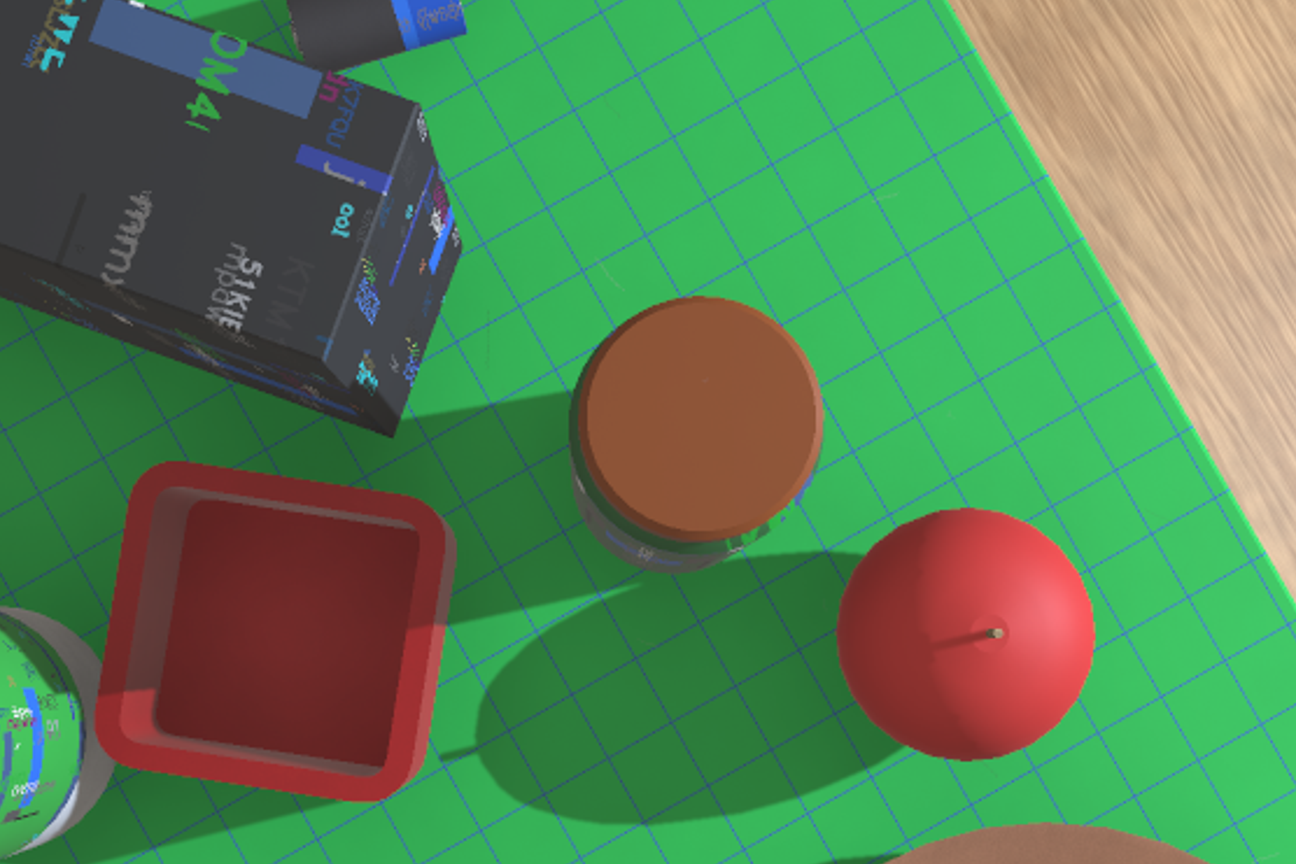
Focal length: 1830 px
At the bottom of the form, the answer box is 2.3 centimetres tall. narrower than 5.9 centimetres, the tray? nope
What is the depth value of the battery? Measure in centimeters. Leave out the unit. 54.6
